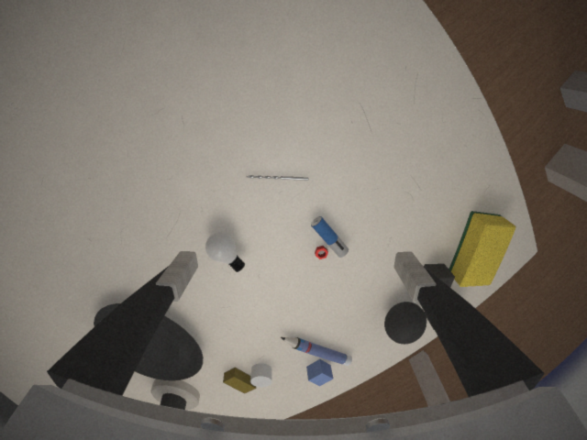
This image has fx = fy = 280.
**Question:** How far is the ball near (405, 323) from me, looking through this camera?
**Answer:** About 31 centimeters

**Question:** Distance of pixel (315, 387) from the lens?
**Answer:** About 43.2 centimeters

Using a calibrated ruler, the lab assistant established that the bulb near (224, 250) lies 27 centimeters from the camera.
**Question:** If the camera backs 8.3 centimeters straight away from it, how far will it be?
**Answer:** 35.3 centimeters

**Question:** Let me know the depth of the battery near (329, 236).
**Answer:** About 28.8 centimeters

